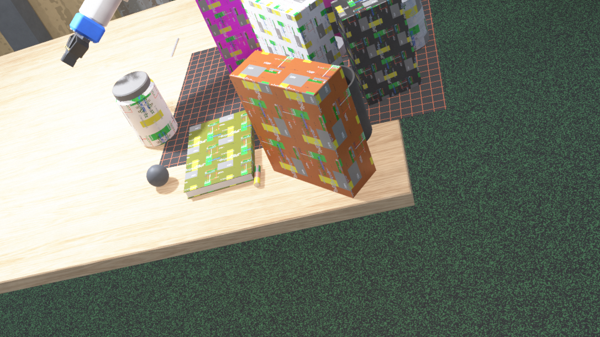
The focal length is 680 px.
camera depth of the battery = 1118 millimeters
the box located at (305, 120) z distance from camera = 950 millimeters
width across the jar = 76 millimeters
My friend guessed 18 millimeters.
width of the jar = 76 millimeters
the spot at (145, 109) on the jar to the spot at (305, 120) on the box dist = 399 millimeters
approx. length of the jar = 144 millimeters
